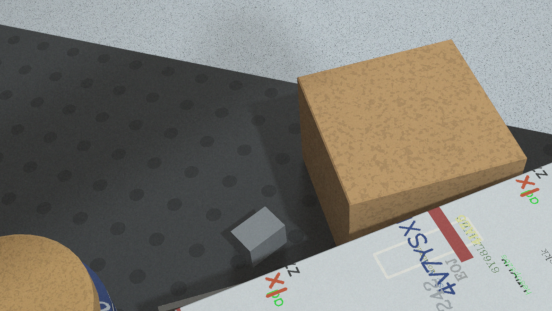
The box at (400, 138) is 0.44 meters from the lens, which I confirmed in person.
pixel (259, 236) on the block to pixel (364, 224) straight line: 0.08 meters
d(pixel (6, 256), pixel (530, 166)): 0.35 meters
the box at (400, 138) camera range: 0.44 meters
